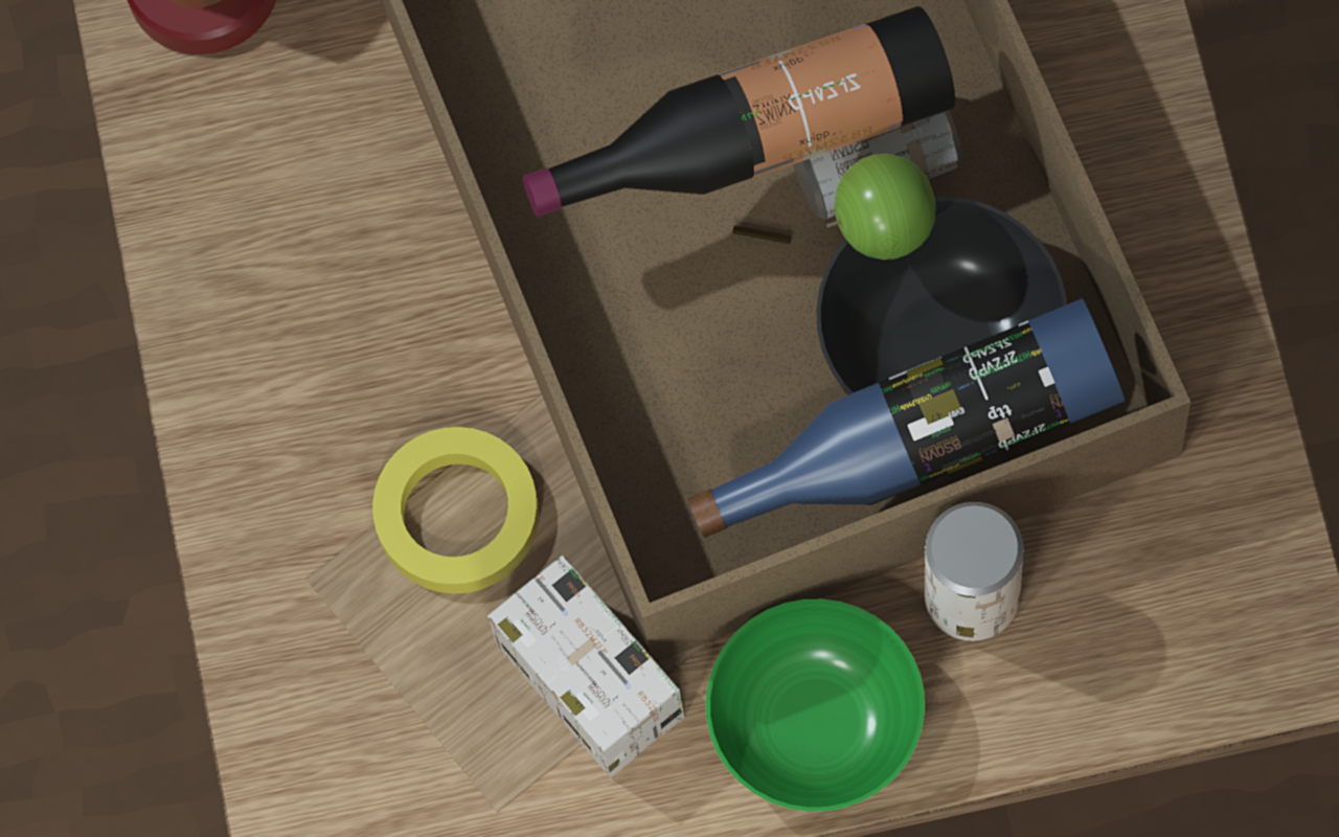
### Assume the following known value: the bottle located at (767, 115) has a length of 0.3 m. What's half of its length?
0.15 m

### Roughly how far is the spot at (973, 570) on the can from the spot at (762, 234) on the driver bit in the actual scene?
0.33 m

